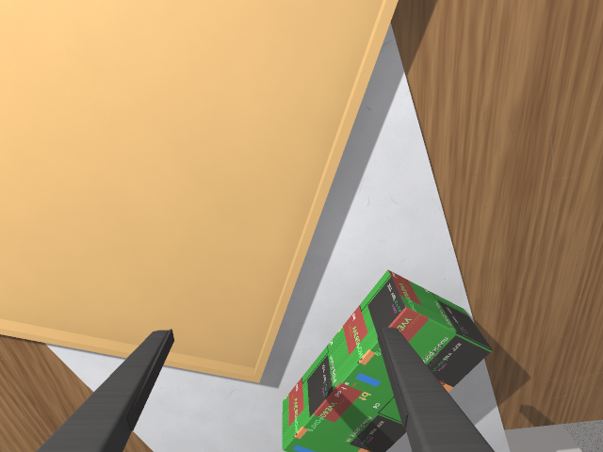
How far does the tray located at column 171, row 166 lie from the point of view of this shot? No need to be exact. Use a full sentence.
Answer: The camera is separated from the tray located at column 171, row 166 by 19 centimetres.
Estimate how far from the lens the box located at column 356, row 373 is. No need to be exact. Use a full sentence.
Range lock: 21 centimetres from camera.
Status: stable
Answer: The box located at column 356, row 373 sits 21 centimetres from the camera.
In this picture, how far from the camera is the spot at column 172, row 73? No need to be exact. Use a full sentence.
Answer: The distance from the camera to the spot at column 172, row 73 is 17 centimetres.
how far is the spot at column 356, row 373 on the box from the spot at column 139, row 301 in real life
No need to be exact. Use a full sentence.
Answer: From the spot at column 356, row 373 on the box to the spot at column 139, row 301 it is 14 centimetres.
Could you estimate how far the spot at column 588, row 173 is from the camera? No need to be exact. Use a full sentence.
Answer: The spot at column 588, row 173 is at a depth of 20 centimetres.
